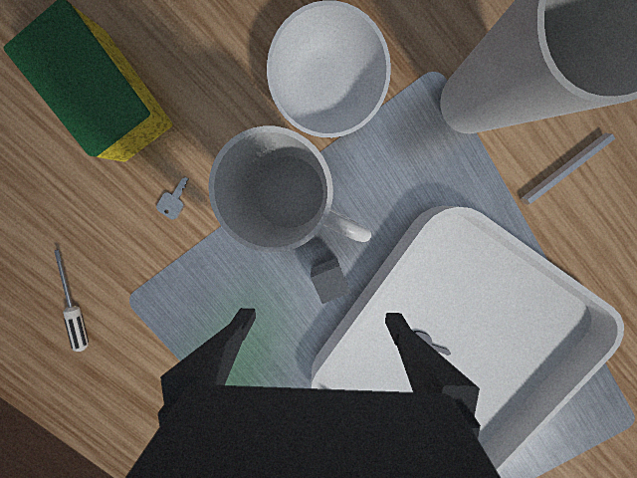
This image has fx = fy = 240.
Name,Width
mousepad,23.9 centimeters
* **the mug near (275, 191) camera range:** 21.5 centimeters
